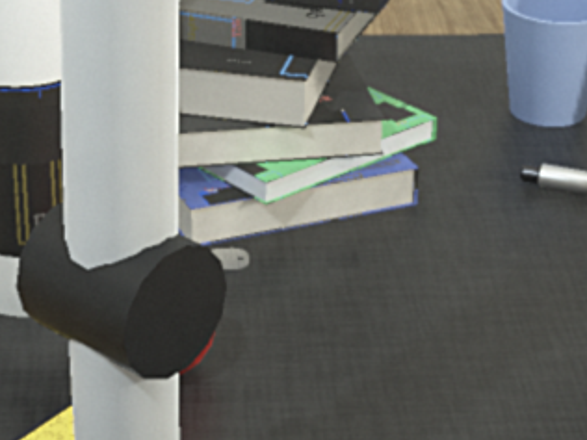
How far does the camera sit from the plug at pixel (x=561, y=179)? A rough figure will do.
123 cm.

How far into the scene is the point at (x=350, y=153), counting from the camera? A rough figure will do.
118 cm.

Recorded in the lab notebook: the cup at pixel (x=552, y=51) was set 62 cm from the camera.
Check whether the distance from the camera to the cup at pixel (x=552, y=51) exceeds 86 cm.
No.

